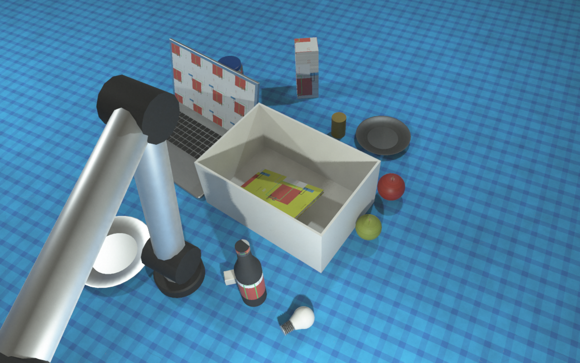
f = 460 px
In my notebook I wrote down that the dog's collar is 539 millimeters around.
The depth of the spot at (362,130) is 1414 millimeters.
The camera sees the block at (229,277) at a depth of 1116 millimeters.
